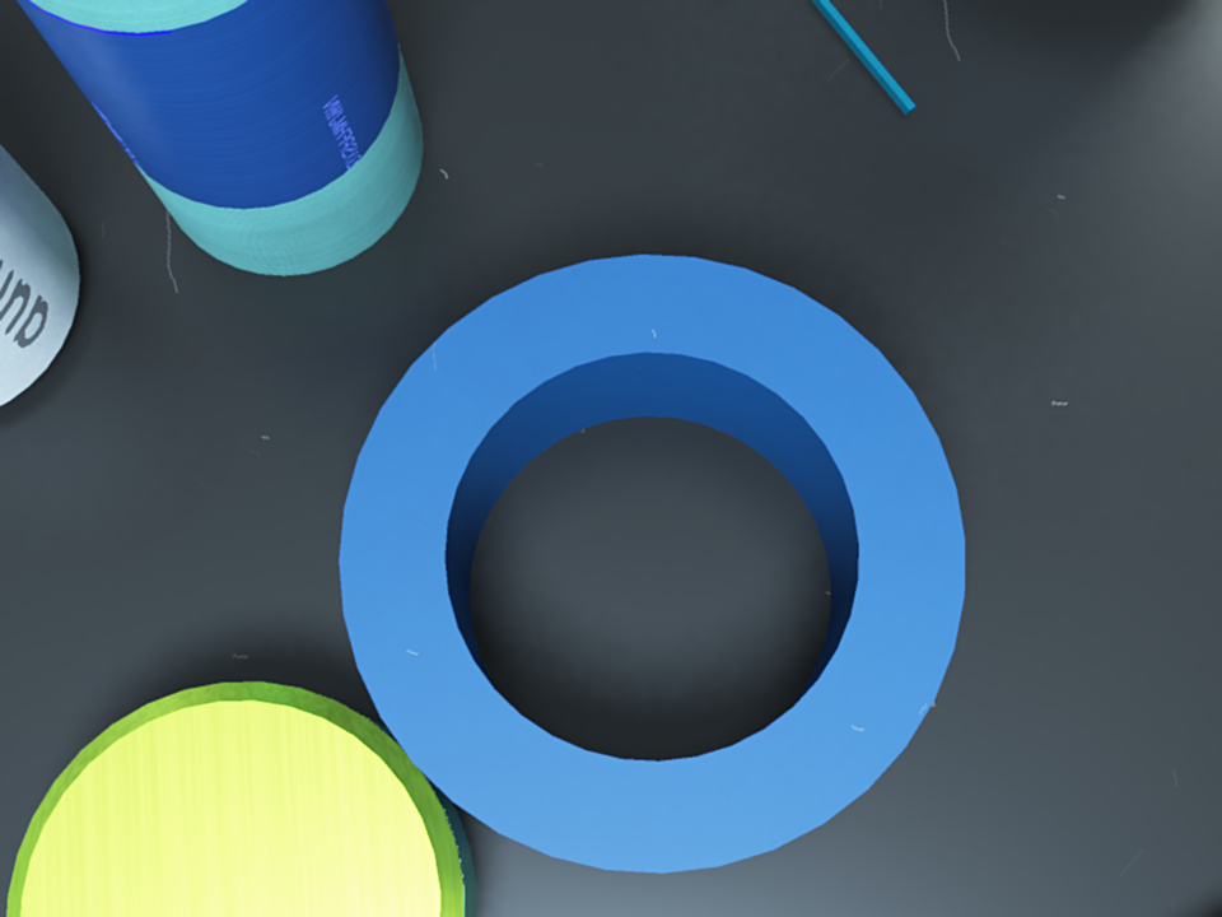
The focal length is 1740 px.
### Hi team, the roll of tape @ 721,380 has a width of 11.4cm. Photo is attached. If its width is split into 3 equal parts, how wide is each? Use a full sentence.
That would be 3.8cm.

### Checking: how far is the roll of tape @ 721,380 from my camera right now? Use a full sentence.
The roll of tape @ 721,380 is at a depth of 33.7cm.

